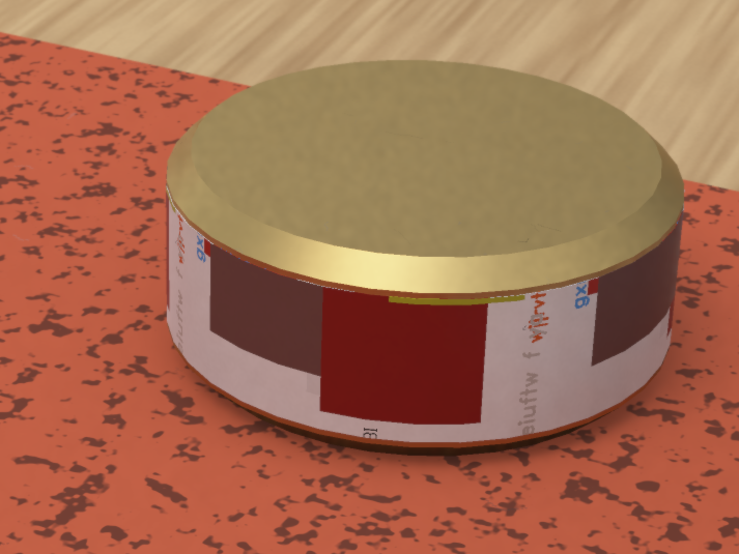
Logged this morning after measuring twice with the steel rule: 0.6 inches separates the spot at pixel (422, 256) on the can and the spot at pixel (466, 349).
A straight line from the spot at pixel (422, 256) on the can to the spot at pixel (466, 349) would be 0.6 inches long.
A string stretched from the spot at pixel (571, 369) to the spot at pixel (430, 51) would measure 6.4 inches.
